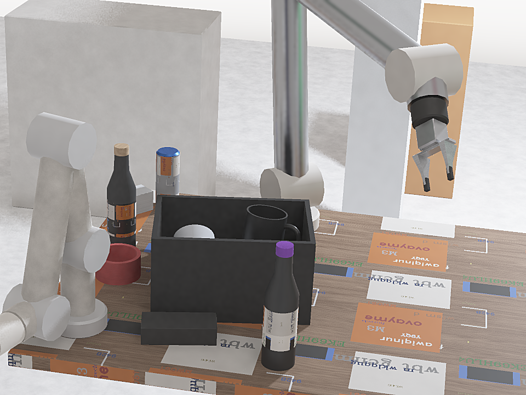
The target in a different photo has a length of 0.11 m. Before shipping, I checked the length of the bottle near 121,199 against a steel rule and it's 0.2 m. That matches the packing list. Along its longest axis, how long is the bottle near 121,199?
0.2 m
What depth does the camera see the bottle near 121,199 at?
2.27 m
